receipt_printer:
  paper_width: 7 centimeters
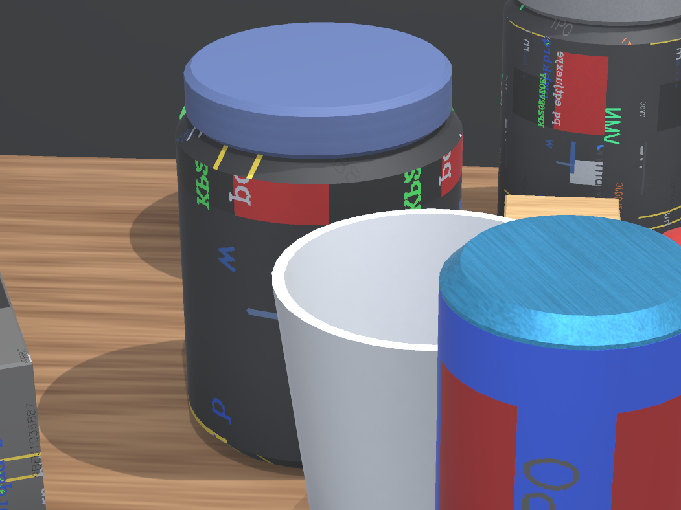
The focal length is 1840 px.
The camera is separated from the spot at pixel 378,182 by 49.6 centimeters.
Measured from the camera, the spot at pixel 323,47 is 53.3 centimeters away.
